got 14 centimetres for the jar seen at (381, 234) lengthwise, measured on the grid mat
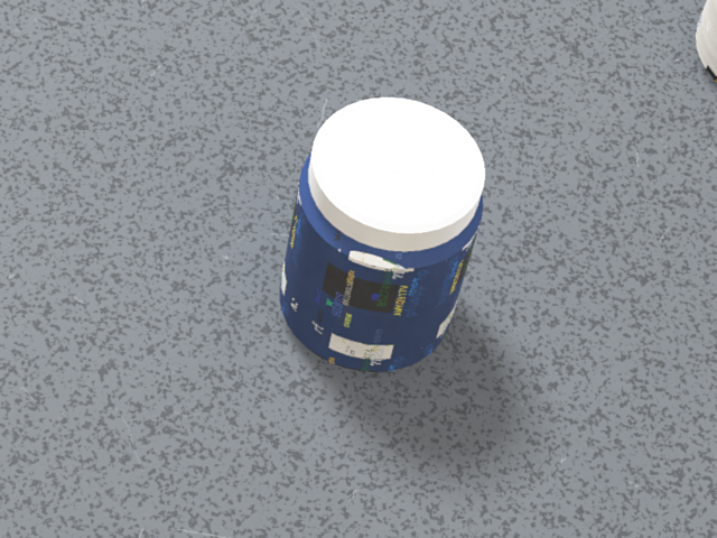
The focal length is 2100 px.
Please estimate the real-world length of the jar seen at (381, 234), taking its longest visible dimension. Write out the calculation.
Actual size: about 14.0 cm (as stated)
Answer: 14.0 cm
